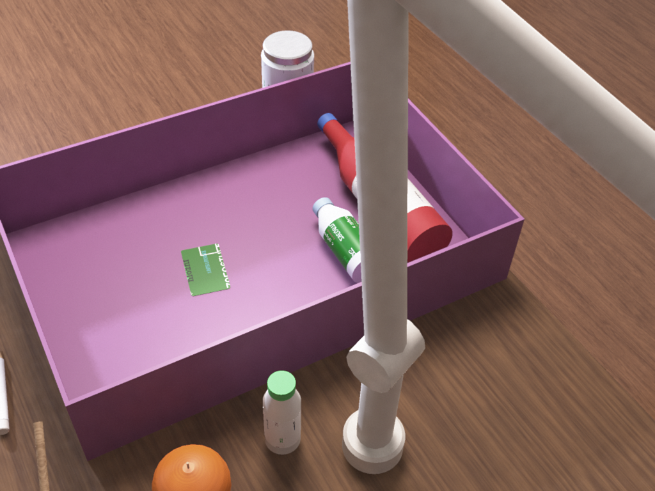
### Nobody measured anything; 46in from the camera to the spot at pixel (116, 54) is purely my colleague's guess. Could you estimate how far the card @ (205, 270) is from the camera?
44.3in

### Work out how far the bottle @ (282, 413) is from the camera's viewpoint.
34.6in

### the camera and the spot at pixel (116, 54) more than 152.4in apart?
No

